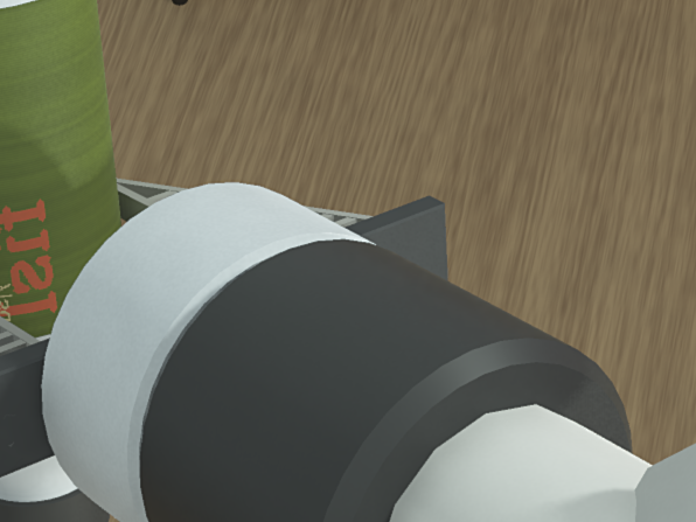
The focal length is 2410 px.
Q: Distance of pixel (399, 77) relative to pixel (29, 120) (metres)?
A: ~1.662 meters.
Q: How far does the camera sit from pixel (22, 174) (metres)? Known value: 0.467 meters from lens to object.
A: 0.467 meters.
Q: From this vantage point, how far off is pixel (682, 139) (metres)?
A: ~2.028 meters.
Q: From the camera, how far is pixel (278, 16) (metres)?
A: ~2.13 meters.
